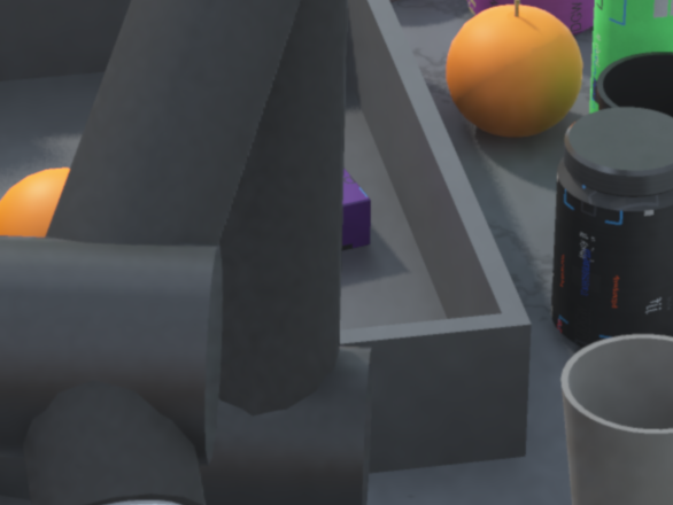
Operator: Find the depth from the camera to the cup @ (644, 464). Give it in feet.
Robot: 6.5 feet
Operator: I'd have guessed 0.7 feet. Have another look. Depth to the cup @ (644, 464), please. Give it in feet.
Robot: 6.5 feet
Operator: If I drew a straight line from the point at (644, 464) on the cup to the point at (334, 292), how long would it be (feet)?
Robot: 0.7 feet
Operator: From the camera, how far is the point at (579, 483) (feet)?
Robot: 6.6 feet
